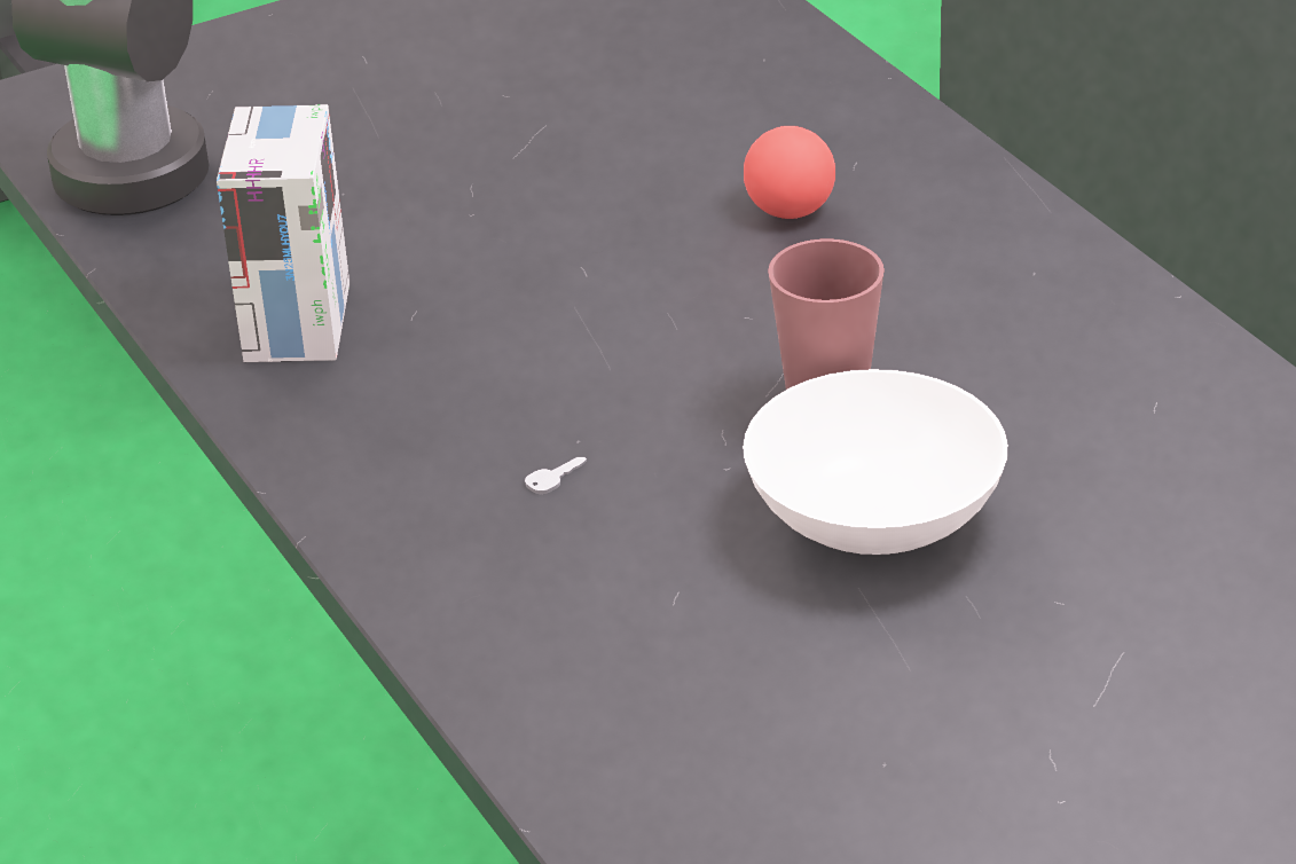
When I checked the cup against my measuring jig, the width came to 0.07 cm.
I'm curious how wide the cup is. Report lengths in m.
0.07 cm can't be right. It looks like about 0.07 m.
